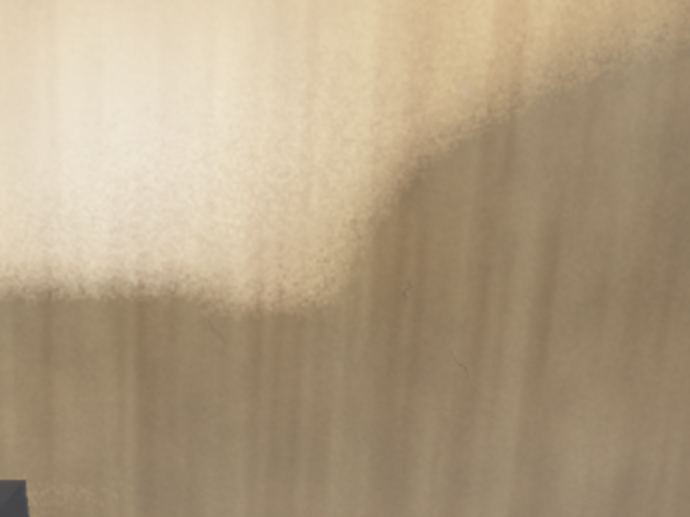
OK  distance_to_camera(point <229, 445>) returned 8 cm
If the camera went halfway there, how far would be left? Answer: 4 cm
